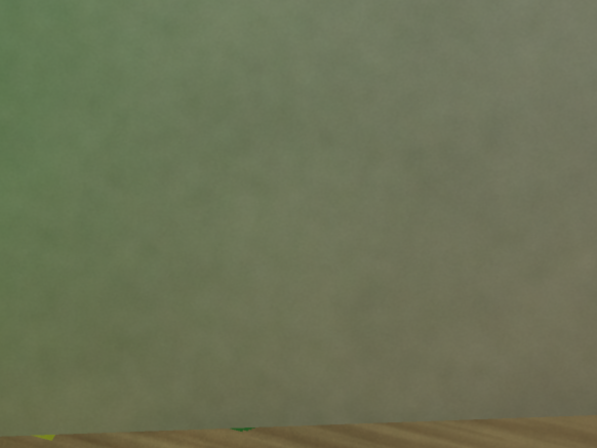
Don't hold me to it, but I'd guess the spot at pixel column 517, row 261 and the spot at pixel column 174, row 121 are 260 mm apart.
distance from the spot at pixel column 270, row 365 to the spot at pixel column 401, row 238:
56 mm
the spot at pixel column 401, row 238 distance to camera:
387 mm
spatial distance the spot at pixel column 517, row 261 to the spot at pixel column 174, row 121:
95 mm
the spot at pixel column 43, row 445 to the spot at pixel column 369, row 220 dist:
116 mm
